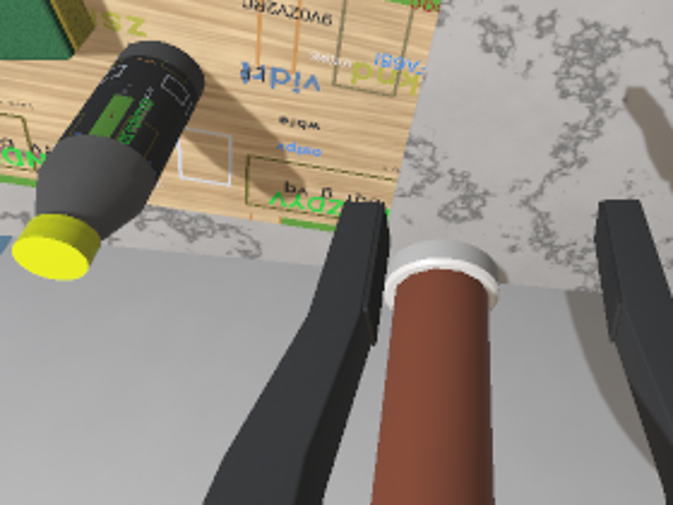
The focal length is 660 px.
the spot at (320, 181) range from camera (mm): 463
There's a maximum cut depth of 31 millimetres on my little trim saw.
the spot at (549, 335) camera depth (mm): 837
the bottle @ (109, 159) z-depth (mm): 337
